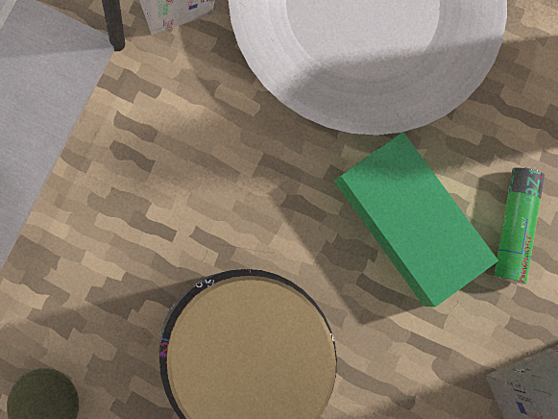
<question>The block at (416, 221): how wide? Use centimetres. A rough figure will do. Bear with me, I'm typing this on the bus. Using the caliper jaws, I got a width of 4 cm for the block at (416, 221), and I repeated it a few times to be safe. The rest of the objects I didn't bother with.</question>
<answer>You said it's 4 cm.</answer>
